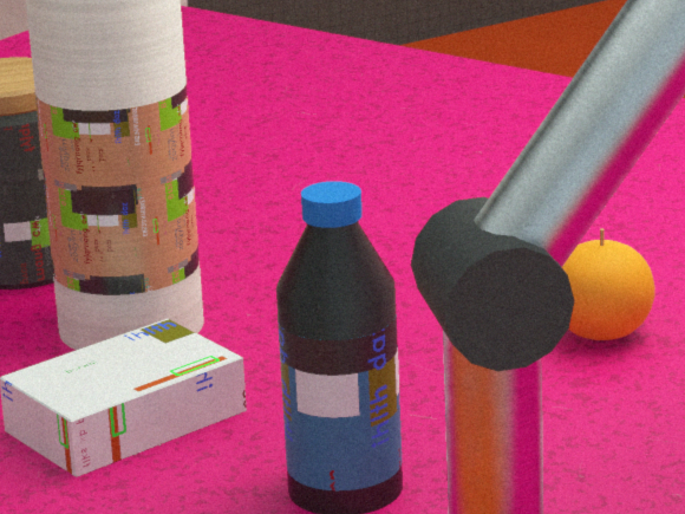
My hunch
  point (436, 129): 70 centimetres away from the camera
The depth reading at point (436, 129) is 167.5 centimetres.
